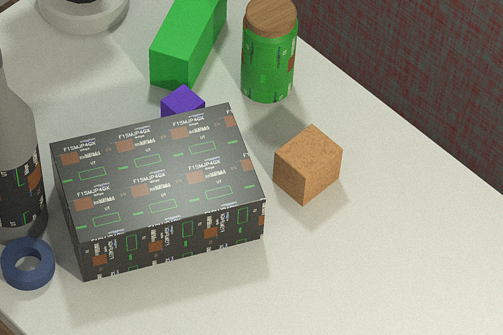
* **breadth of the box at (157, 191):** 0.7 feet.
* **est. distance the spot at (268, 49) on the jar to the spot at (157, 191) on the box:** 0.7 feet.
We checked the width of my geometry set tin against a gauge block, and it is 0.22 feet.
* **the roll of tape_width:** 0.2 feet.
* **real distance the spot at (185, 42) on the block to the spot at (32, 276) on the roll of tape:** 1.1 feet.
